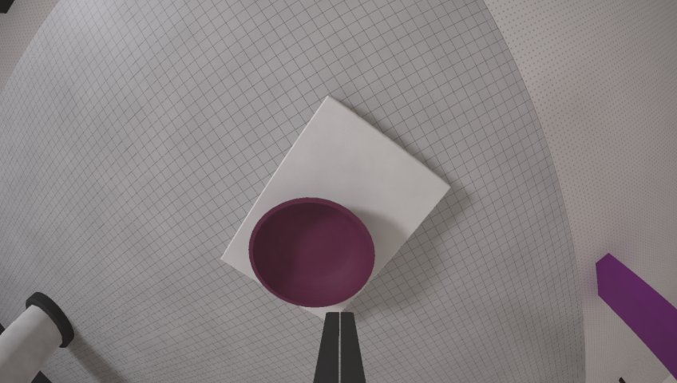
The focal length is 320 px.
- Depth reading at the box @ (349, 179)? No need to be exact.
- Around 9 inches
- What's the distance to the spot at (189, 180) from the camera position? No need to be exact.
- Around 9 inches
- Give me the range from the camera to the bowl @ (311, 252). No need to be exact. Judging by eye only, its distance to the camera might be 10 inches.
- Around 9 inches
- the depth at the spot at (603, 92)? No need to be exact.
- Around 40 inches
